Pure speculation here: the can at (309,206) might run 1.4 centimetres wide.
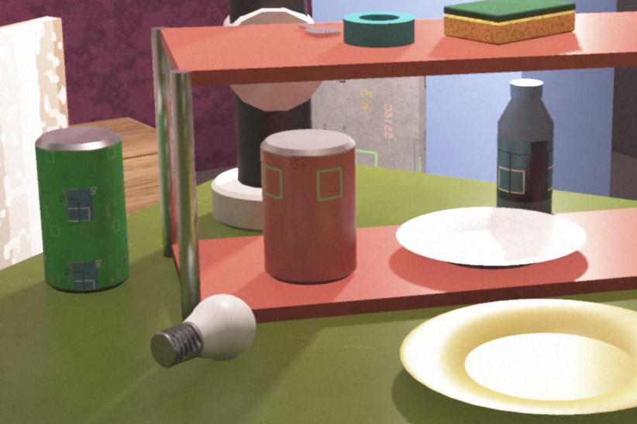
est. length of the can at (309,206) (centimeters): 12.3
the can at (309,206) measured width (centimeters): 7.2
